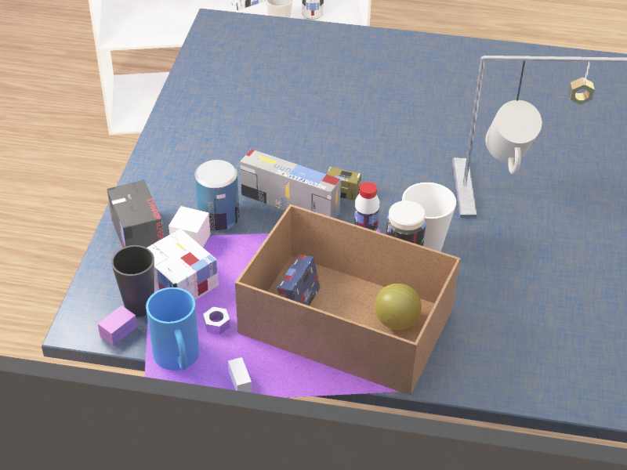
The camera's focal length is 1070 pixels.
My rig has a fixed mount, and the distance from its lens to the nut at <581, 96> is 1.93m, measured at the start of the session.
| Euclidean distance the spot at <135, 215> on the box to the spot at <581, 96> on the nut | 0.83m |
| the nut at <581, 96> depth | 1.93m |
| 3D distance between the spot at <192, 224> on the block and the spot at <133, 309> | 0.2m |
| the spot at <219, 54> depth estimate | 2.39m |
